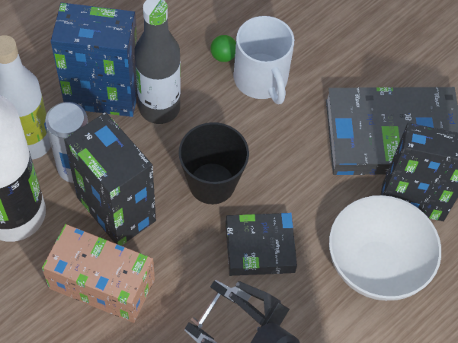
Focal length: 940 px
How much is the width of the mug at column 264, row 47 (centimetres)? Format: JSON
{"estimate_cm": 7.7}
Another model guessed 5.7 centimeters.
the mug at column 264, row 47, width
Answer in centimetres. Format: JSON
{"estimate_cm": 7.7}
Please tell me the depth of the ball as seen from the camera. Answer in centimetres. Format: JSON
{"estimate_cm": 136.8}
